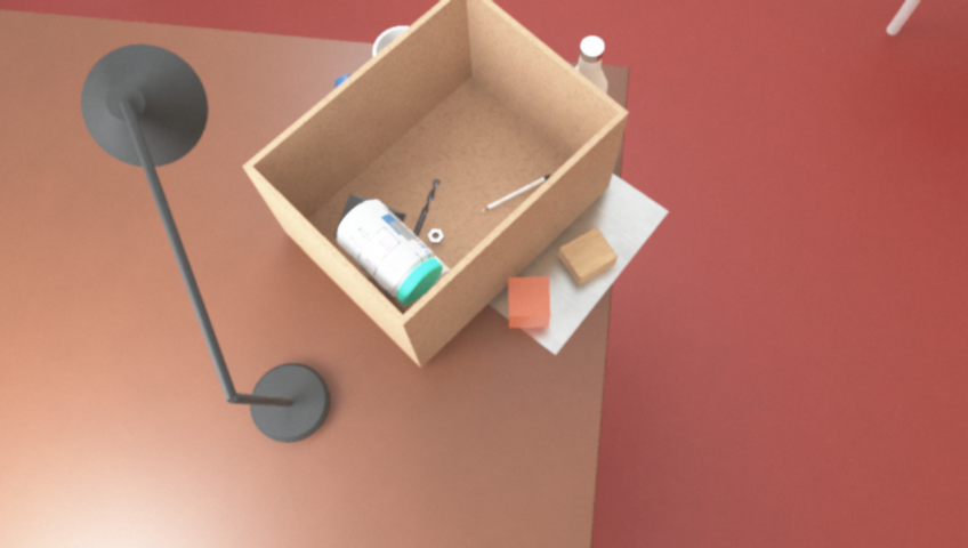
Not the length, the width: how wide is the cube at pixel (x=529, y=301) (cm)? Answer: 5.6 centimeters
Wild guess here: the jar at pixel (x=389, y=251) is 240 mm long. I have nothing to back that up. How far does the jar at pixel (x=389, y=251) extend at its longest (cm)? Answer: 13.5 centimeters
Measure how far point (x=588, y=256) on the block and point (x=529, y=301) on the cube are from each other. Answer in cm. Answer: 11.8 centimeters
